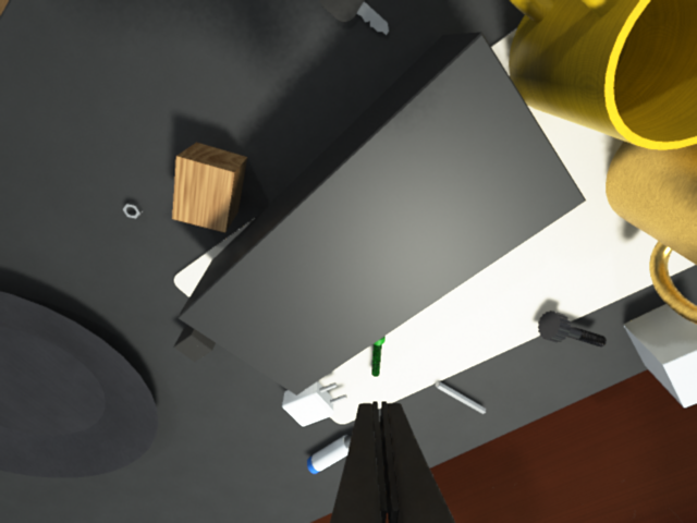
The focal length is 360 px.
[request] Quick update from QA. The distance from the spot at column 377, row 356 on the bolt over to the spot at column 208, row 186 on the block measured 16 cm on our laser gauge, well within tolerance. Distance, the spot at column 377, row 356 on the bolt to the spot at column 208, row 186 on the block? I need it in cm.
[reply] 16
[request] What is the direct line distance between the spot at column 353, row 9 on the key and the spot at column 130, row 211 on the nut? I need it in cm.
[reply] 15.9
